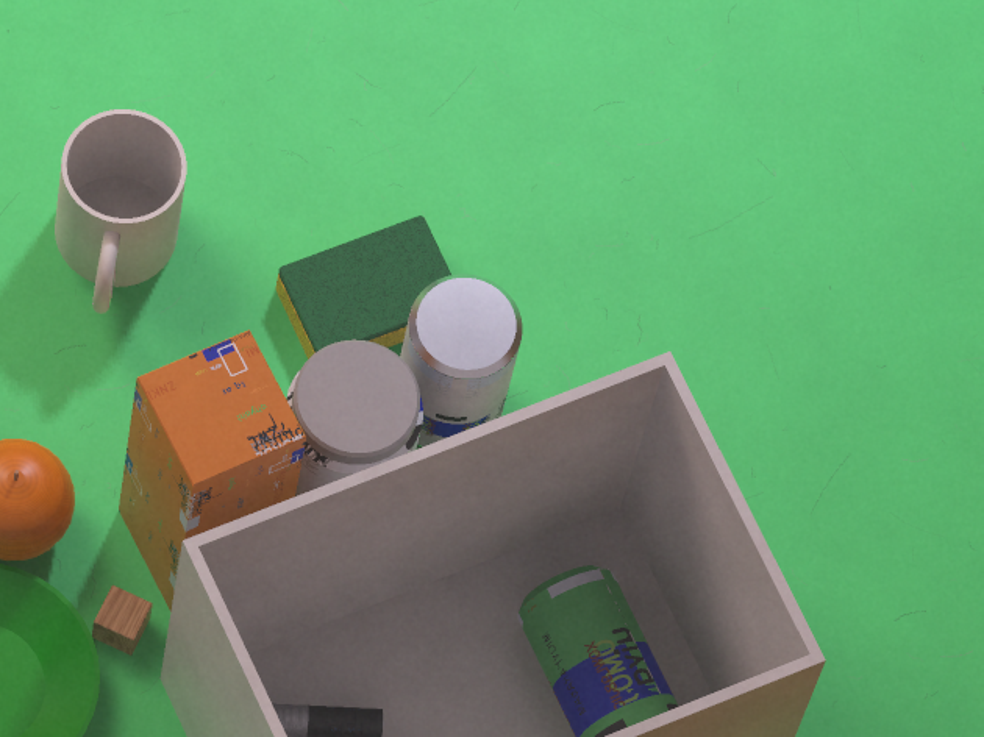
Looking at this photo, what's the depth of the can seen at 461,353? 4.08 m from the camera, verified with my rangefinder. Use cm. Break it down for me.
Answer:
Distance ≈ 408.0 cm (your figure)
No estimate is needed, so the answer is 408.0 cm.
